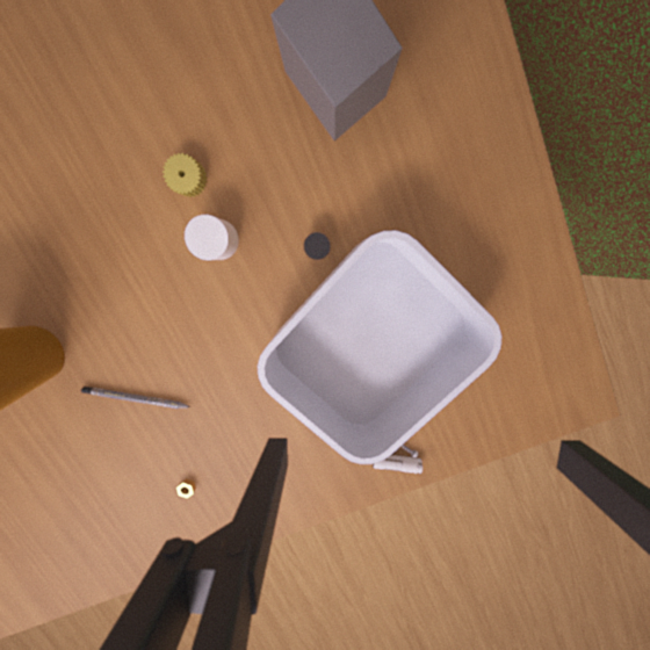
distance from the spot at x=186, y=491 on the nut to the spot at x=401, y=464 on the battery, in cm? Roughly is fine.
24
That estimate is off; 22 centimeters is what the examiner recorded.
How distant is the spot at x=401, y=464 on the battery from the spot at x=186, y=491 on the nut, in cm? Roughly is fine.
22
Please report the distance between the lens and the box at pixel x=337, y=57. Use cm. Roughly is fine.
19
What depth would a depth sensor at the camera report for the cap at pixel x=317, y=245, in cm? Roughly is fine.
25
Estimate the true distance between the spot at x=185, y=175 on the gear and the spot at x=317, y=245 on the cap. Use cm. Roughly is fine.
12
